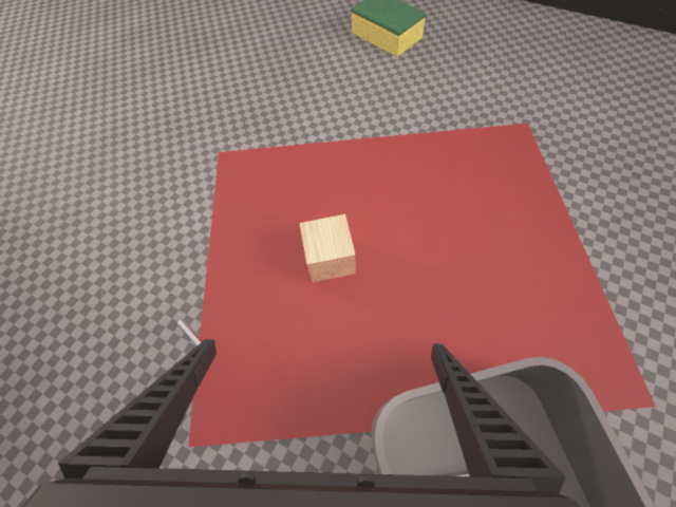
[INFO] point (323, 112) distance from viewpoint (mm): 428
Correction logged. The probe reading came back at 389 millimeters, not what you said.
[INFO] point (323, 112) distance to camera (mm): 389
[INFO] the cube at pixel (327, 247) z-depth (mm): 268
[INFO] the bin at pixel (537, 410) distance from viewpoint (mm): 242
